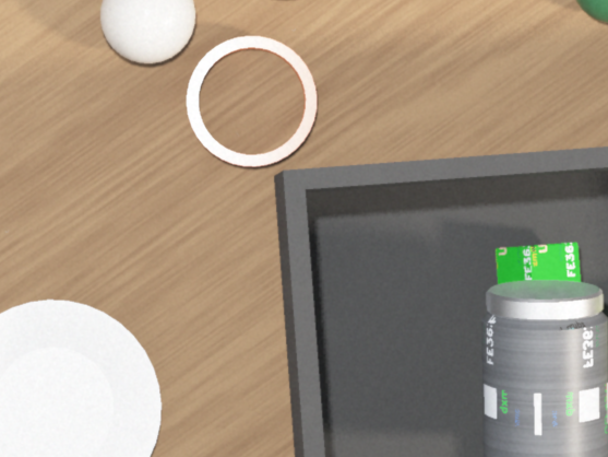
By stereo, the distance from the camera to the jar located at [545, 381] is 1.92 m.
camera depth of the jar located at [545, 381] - 1.92 m.
